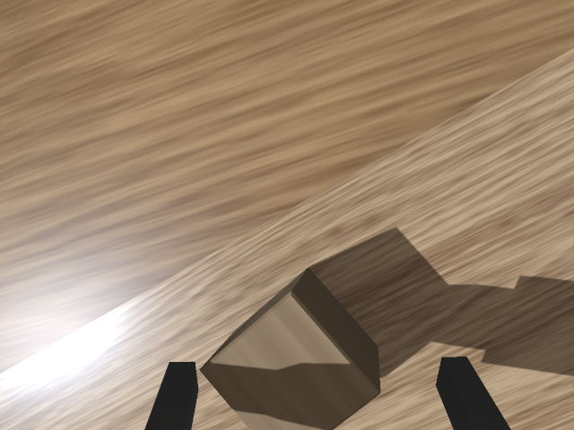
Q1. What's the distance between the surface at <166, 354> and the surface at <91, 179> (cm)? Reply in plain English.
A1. Around 7 cm, point to point.

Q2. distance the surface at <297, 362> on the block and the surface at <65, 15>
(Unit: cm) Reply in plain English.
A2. That's roughly 14 cm.

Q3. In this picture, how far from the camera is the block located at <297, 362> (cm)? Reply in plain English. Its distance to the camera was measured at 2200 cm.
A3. I think there's been a mix-up: it looks like 11 cm, not 2200 cm.

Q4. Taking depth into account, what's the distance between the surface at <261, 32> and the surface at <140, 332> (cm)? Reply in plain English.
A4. Approximately 11 cm.

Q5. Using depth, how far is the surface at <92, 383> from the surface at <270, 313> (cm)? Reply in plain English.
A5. Approximately 9 cm.

